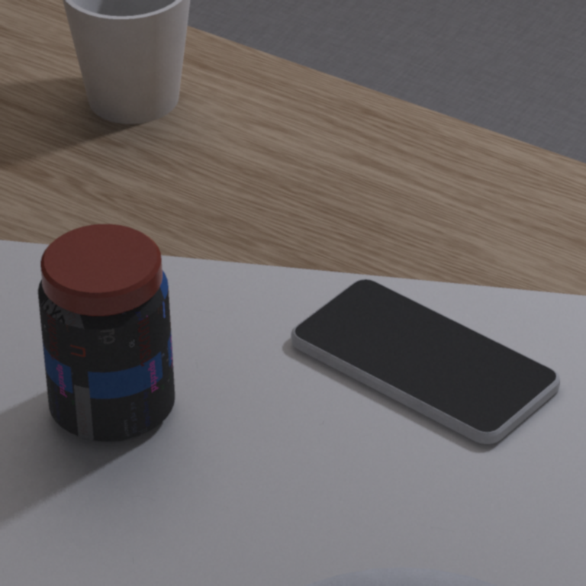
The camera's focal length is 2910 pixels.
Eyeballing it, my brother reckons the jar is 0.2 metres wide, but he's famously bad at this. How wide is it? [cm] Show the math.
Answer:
Depth ~ 149.5 cm
Edges: (42, 338), (170, 327)
Apparent size = sqrt((170 - 42)**2 + (338 - 327)**2) = 128 px
Physical size = depth * apparent size / focal length = 149.5 * 128 / 2910 = 6.6 cm
